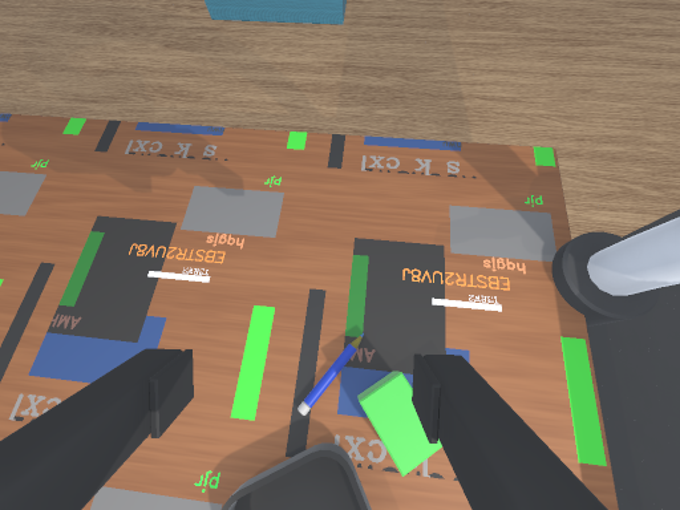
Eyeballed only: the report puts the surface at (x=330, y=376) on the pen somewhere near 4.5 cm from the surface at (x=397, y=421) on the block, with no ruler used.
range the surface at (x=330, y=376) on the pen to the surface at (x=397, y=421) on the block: 7.6 cm.
